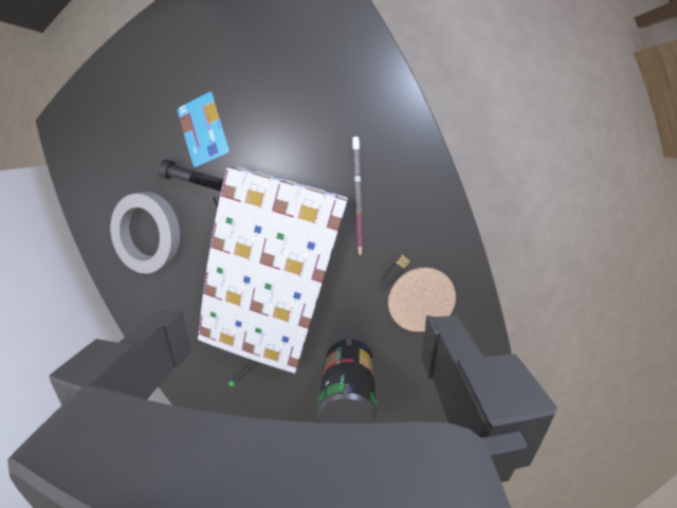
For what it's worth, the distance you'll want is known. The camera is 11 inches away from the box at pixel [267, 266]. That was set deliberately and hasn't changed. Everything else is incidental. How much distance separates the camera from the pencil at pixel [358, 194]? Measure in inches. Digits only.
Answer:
11.2
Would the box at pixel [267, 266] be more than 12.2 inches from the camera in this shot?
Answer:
No.
